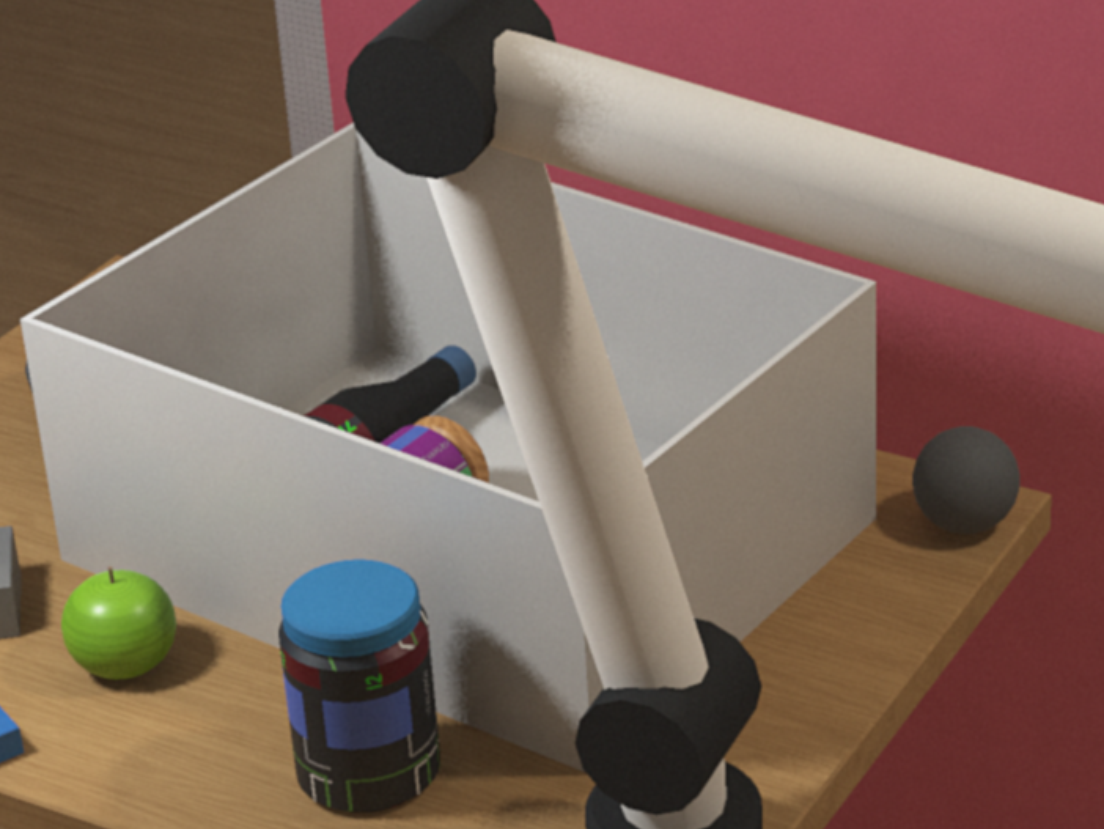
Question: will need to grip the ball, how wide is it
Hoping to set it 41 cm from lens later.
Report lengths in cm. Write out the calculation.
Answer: Depth ≈ 189.1 cm
Edges: (928, 442), (1004, 518)
Size in the image = √((1004 − 928)² + (518 − 442)²) = 107 px
Focal length ≈ 3090 px
Real size = depth × size in the image / focal length = 189.1 × 107 / 3090 = 6.5 cm
